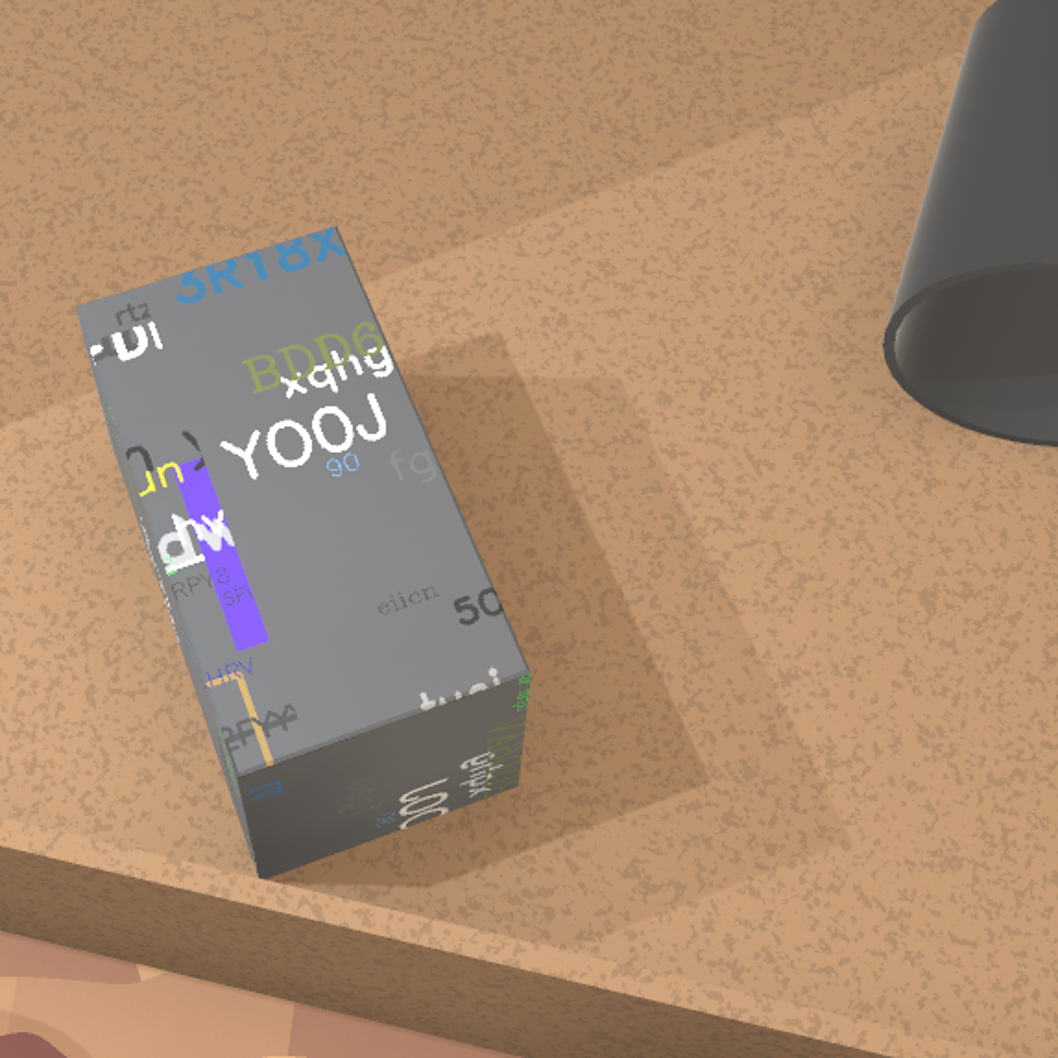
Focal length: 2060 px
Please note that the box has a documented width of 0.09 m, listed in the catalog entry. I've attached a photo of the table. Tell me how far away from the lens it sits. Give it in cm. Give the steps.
Physical size = 9.0 cm (given)
Opposite edges: (162, 595), (453, 497)
Size in the image = √((453 − 162)² + (595 − 497)²) = 307 px
Depth = focal length × physical size ÷ size in the image = 2060 × 9.0 ÷ 307 = 60.4 cm
